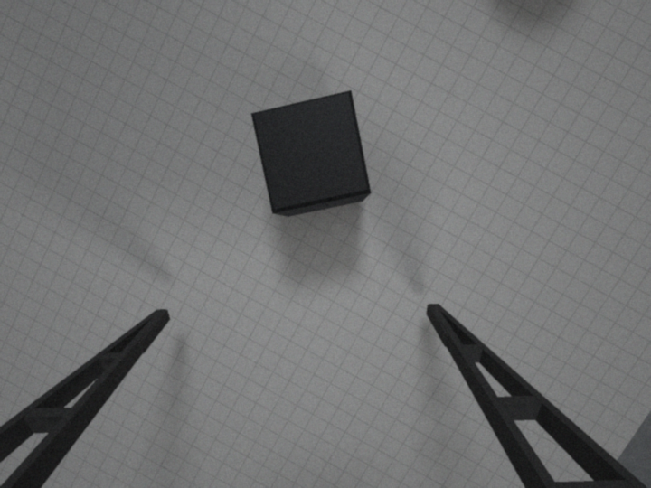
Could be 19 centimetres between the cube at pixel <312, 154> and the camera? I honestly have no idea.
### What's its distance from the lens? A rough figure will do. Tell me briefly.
The cube at pixel <312, 154> sits about 9 centimetres away.

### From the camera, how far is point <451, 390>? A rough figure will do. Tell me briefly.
It's roughly 13 centimetres from the lens.

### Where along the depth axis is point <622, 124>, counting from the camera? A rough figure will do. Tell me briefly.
Maybe 12 centimetres.

